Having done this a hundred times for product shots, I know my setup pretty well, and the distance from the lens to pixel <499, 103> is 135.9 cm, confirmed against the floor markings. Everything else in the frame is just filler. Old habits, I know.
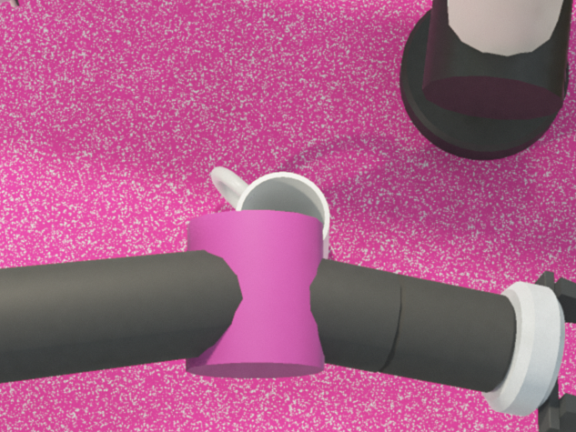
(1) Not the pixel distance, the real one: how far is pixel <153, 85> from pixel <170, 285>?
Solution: 61.3 cm
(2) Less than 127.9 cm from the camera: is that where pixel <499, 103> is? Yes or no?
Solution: no
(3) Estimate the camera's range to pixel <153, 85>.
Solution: 152.8 cm
